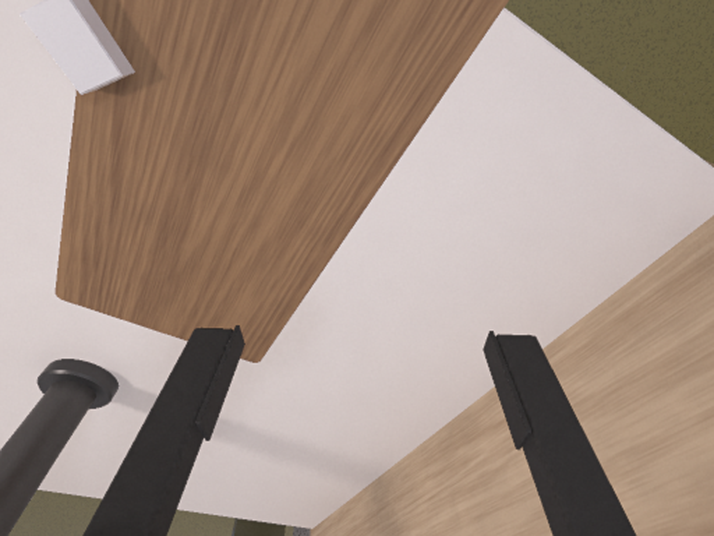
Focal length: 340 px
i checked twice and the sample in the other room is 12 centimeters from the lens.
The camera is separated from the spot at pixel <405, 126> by 27.7 centimeters.
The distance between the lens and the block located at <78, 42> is 22.3 centimeters.
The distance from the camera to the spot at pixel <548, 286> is 38.6 centimeters.
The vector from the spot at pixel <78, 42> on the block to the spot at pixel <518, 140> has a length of 32.7 centimeters.
